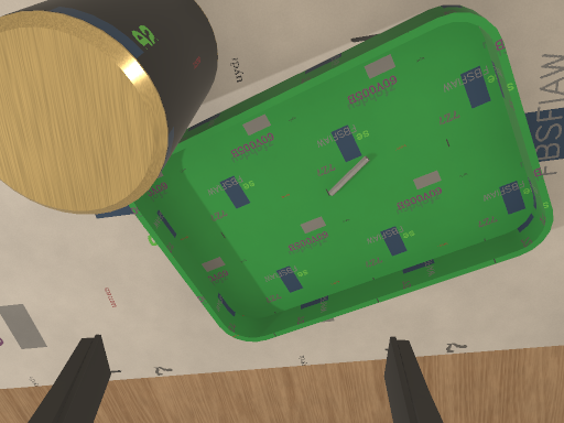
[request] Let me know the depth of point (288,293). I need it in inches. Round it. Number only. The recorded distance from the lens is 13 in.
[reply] 13
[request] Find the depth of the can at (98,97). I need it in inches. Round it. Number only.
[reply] 6
